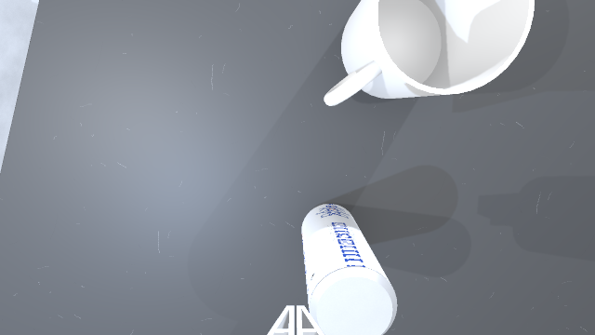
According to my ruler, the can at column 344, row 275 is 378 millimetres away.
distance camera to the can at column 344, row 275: 378 millimetres
